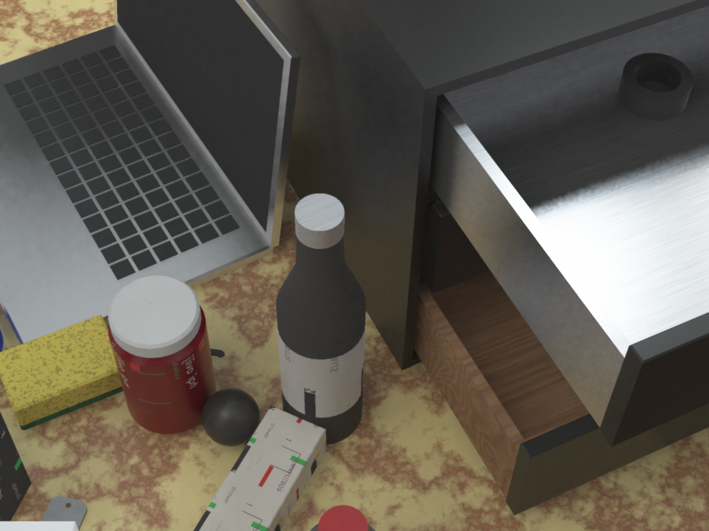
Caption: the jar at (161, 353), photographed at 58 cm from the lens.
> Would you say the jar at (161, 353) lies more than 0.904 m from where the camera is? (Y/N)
N.
